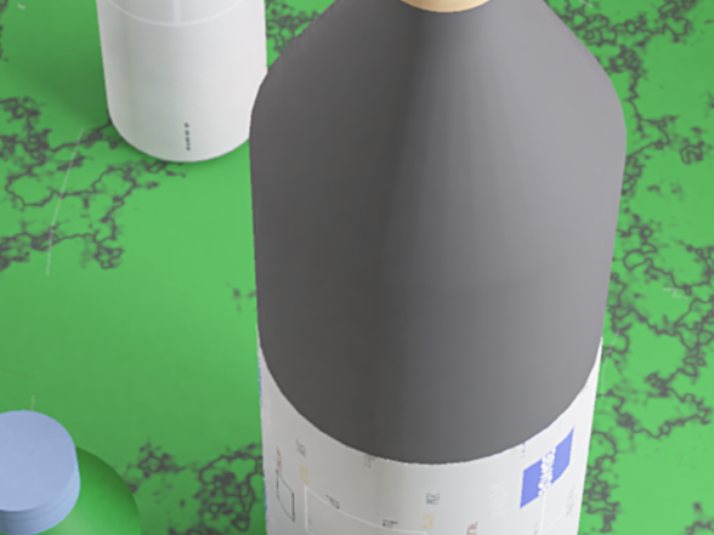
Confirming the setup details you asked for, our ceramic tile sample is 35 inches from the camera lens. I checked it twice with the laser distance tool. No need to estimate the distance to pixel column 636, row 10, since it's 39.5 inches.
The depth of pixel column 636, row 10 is 39.5 inches.
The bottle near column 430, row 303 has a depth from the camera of 26.1 inches.
